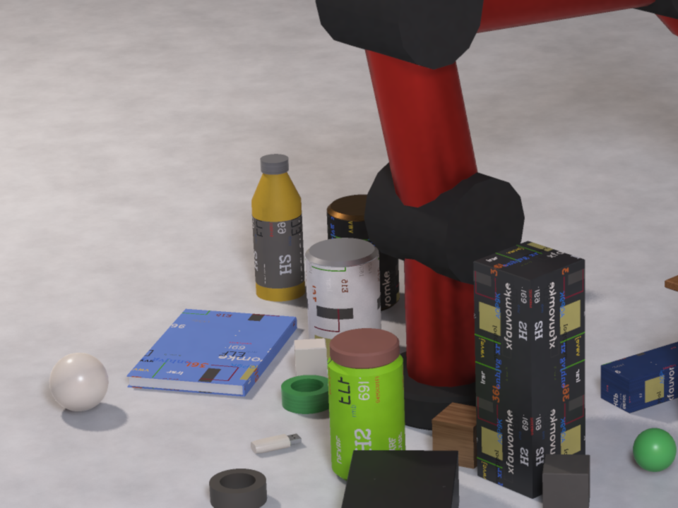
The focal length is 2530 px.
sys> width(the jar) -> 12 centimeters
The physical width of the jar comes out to 12 centimeters.
